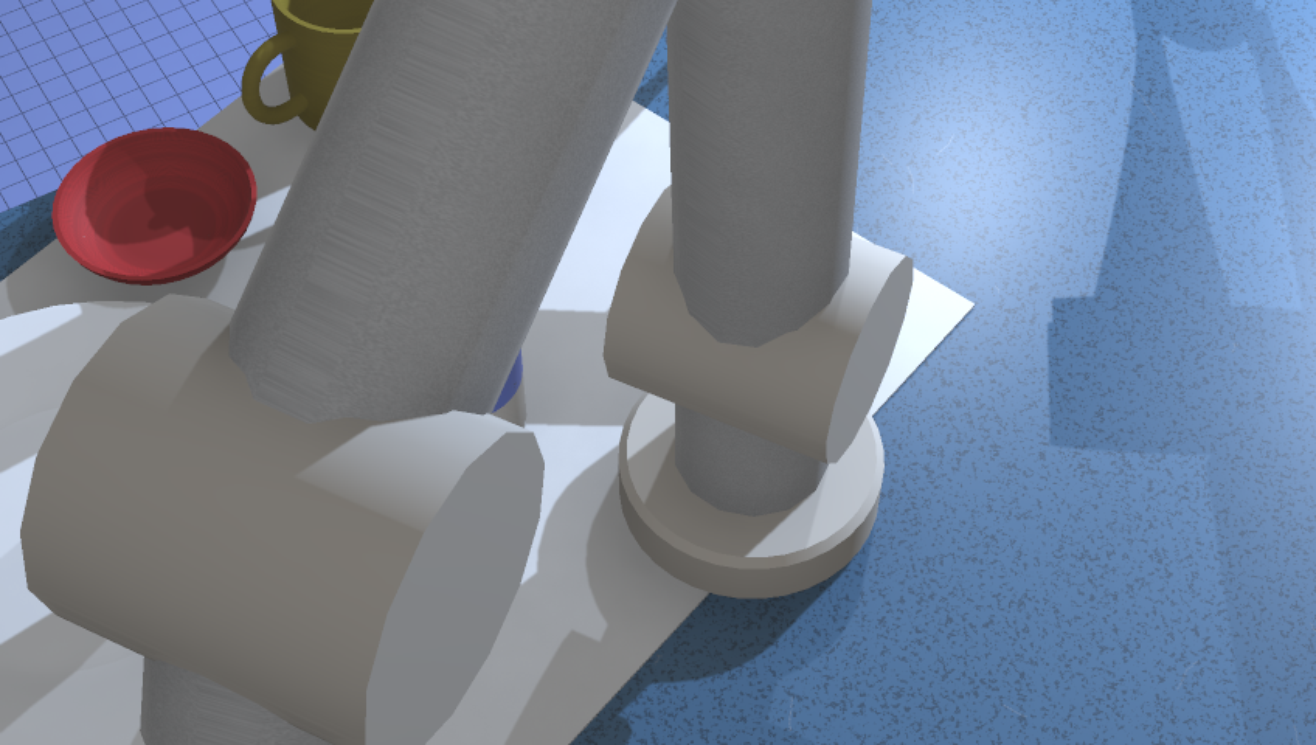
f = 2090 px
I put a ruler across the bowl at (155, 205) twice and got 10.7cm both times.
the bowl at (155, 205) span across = 10.7cm.
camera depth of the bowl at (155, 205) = 114.8cm.
